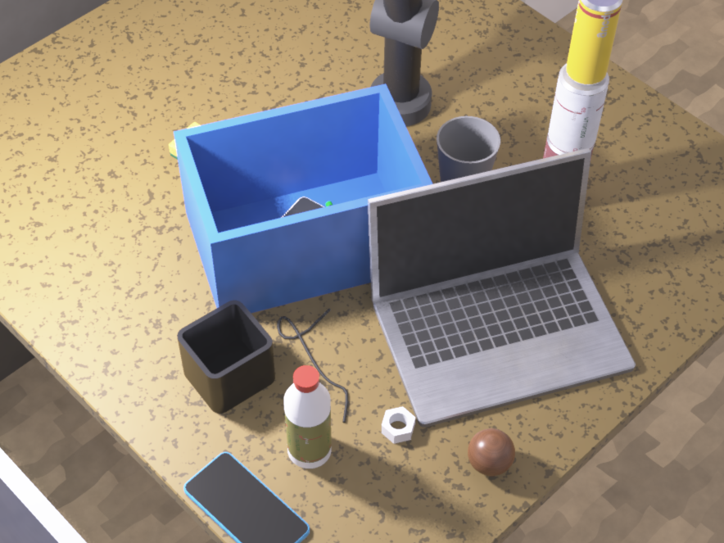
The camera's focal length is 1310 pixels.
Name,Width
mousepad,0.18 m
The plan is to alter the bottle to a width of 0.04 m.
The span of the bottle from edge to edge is 0.05 m.
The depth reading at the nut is 1.66 m.
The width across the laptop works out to 0.3 m.
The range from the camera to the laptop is 1.8 m.
